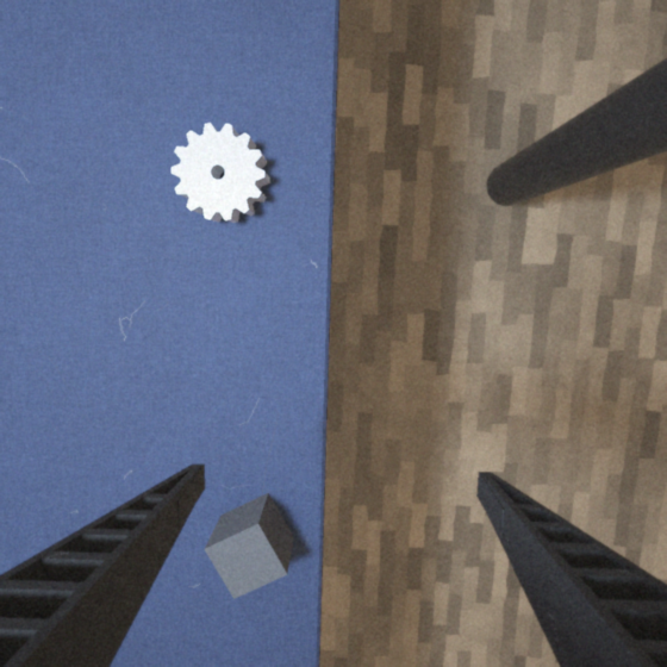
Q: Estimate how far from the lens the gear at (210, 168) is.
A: Approximately 25 cm
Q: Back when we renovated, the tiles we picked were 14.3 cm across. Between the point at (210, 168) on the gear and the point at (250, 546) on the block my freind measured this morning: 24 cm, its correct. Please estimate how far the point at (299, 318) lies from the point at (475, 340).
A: Approximately 88.4 cm
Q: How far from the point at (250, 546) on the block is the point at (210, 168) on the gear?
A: 24 cm
